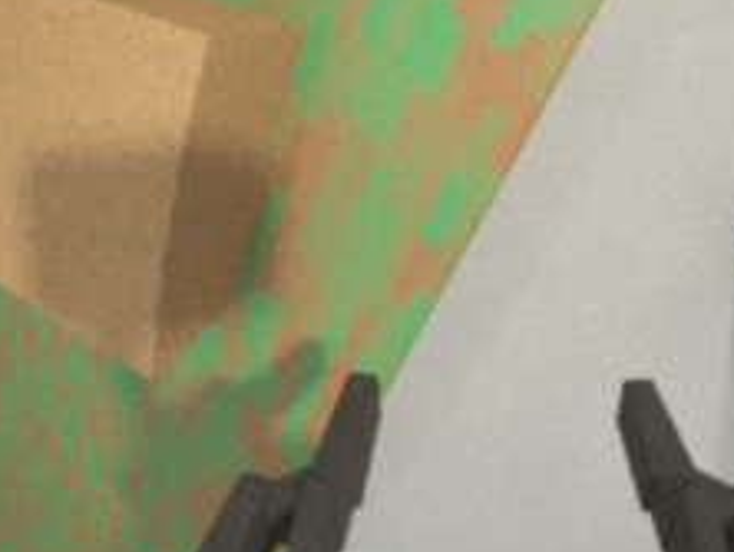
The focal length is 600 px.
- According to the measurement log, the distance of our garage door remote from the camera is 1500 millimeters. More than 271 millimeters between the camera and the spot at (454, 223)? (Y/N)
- N
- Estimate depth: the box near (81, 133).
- About 175 millimeters
